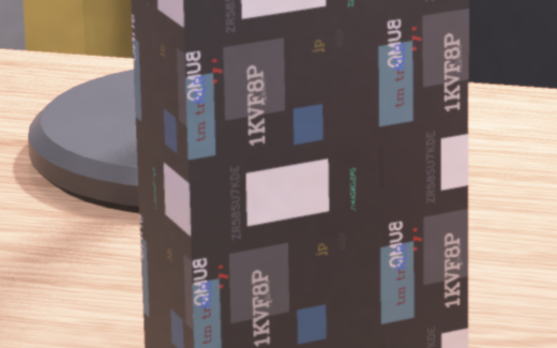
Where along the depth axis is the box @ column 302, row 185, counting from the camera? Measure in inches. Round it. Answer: 33
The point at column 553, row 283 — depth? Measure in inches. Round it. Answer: 39
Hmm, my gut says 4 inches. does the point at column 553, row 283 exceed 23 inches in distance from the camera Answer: yes
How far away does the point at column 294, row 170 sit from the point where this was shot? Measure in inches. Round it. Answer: 33
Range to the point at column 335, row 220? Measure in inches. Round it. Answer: 34
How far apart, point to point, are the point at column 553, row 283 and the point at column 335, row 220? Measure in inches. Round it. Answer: 7
